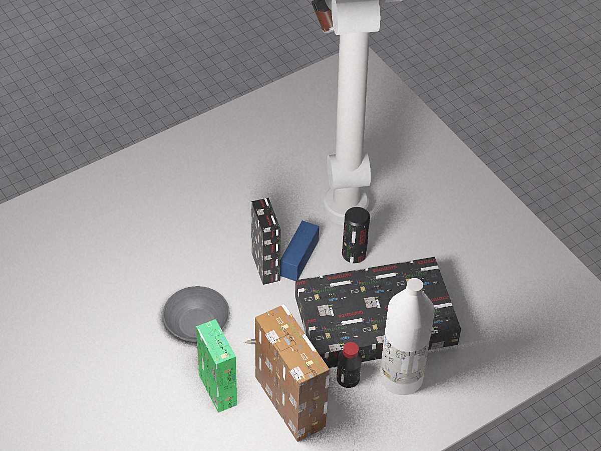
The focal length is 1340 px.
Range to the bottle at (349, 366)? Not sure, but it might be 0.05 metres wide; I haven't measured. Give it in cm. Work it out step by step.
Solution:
Real size ≈ 4.5 cm
Edges: (338, 363), (360, 366)
Size in pixels = √((360 − 338)² + (366 − 363)²) = 22 px
Distance from the camera = focal length × real size / size in pixels = 1340 × 4.5 / 22 = 274.1 cm
